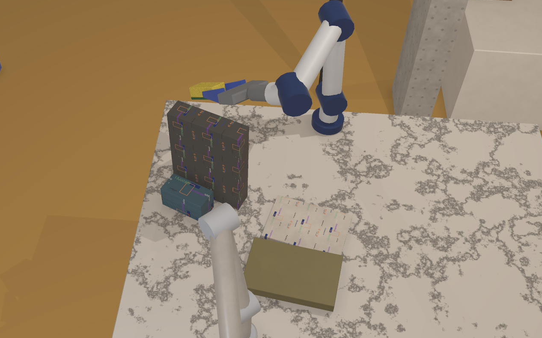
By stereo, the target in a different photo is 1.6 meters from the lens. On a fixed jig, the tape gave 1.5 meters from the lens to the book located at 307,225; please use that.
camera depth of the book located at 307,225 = 1.5 meters
